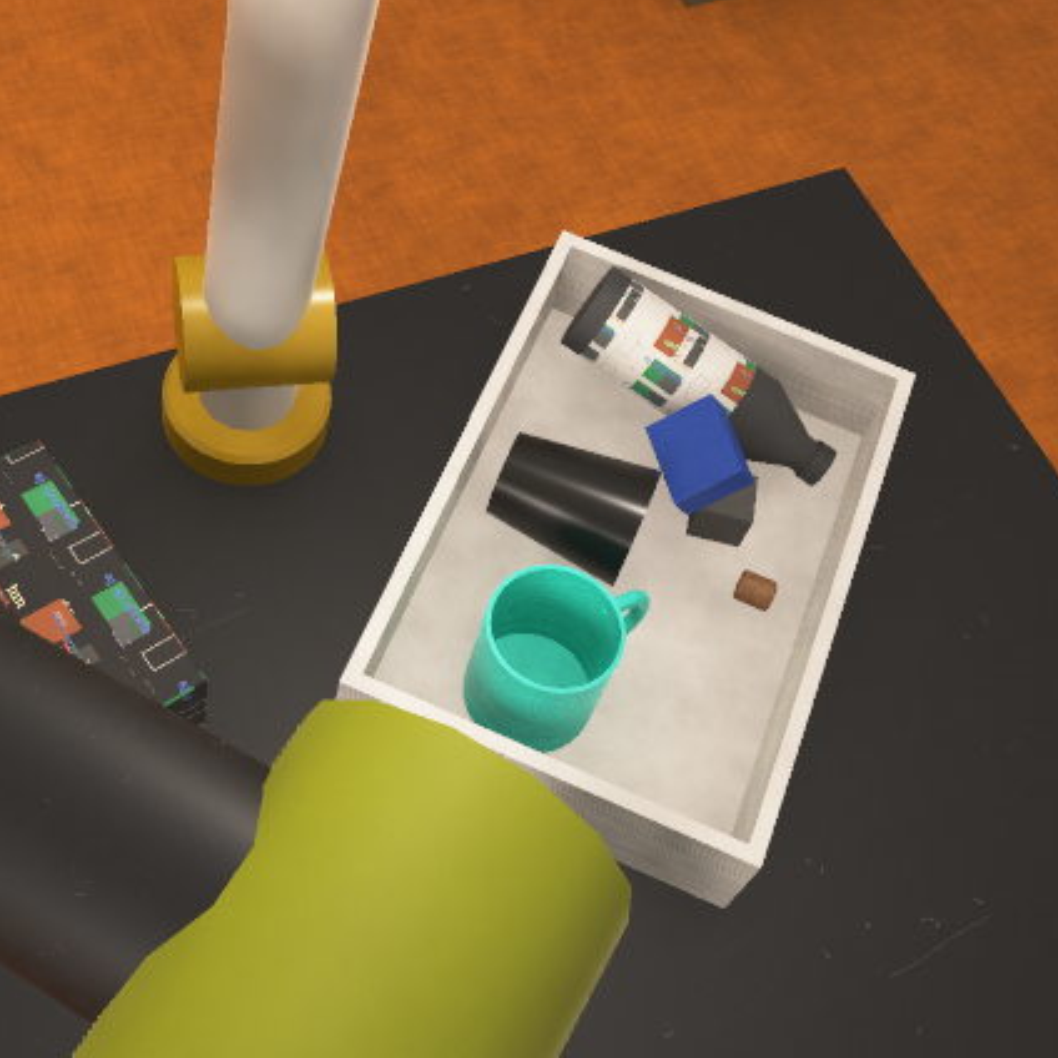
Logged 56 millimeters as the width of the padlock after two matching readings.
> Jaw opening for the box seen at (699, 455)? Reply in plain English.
Something like 51 millimeters.
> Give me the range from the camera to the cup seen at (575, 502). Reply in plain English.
I'd estimate 1068 millimeters.
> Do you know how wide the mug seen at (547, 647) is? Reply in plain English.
Looks like 85 millimeters.
